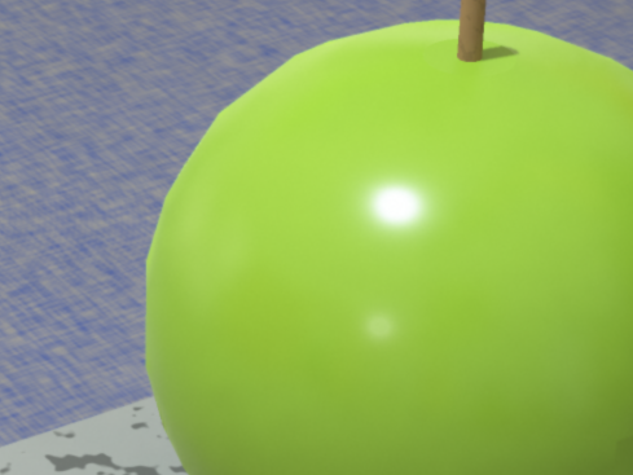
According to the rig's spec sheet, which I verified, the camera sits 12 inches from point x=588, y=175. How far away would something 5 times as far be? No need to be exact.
60 inches
